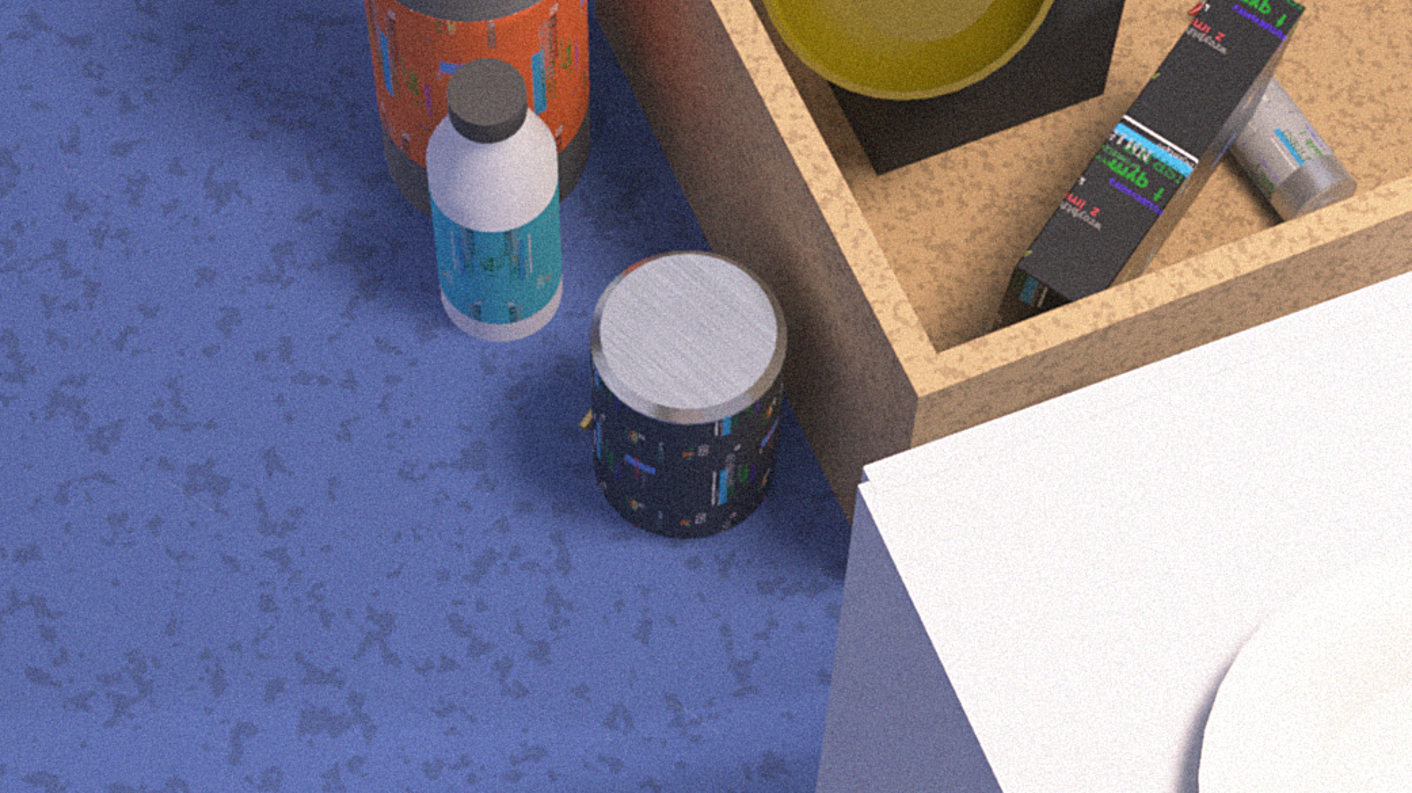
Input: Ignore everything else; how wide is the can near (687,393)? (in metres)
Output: Looks like 0.071 m.
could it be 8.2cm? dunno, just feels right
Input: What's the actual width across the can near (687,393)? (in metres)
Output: 0.071 m or so.
